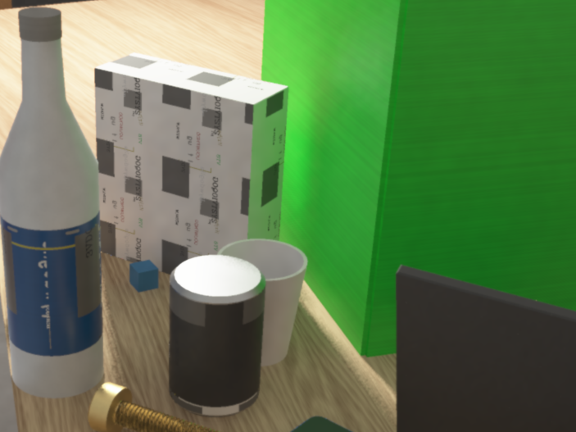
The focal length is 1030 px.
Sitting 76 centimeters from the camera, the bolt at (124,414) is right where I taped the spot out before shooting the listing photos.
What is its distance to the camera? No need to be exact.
76 centimeters

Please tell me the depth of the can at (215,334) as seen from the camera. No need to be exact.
approx. 77 centimeters

